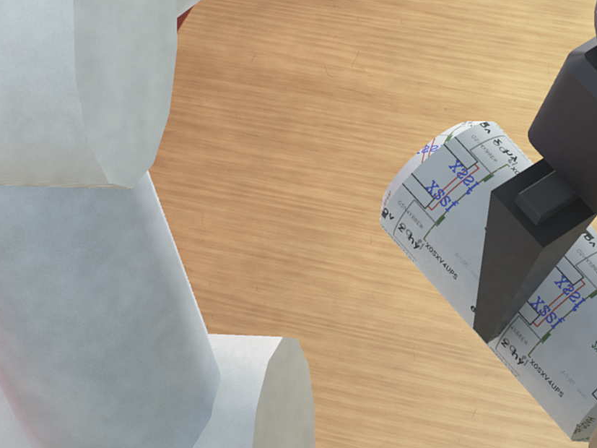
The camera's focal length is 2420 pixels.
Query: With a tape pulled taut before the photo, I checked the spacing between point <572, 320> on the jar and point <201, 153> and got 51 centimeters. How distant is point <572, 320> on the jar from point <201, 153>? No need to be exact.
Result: 51 centimeters
